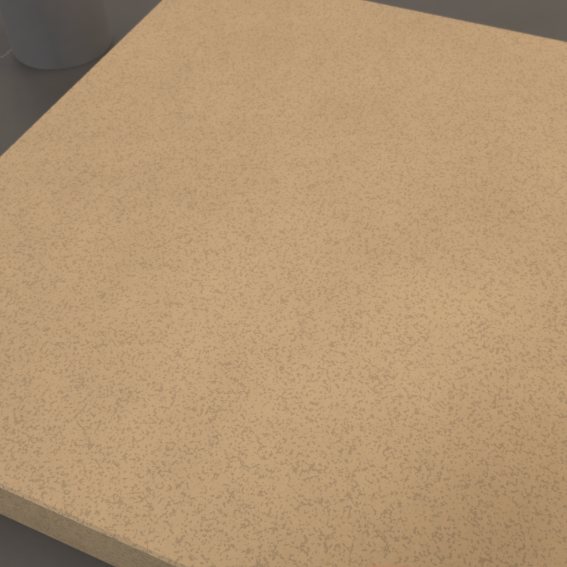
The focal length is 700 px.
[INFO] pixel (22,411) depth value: 18 cm
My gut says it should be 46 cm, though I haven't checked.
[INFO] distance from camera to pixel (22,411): 18 cm
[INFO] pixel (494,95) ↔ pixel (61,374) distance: 18 cm
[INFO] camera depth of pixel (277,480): 17 cm
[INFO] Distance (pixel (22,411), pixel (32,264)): 5 cm
